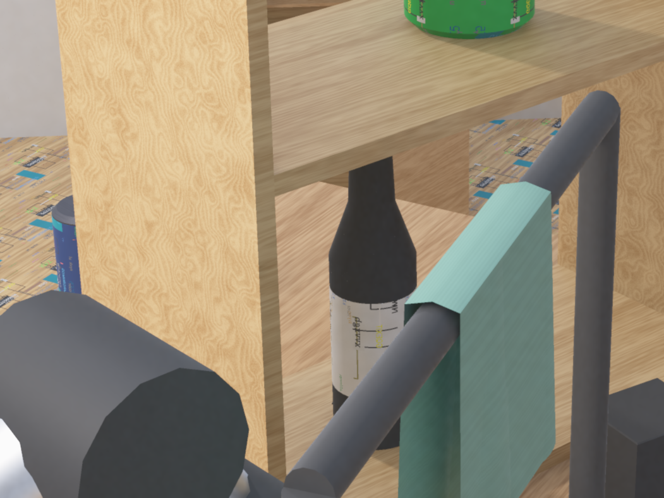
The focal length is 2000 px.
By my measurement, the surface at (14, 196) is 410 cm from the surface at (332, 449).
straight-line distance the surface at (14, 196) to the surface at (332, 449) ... 410 cm
